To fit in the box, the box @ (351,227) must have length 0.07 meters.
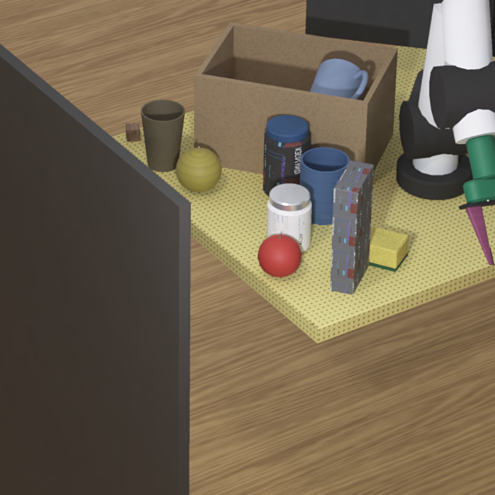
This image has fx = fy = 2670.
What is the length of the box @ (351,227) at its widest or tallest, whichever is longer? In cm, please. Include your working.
Depth ≈ 420.4 cm
Endpoints: (348, 293), (354, 161)
Size in pixels = √((354 - 348)² + (293 - 161)²) = 132 px
Actual size = depth · size in pixels / focal length = 420.4 · 132 / 2670 = 20.8 cm
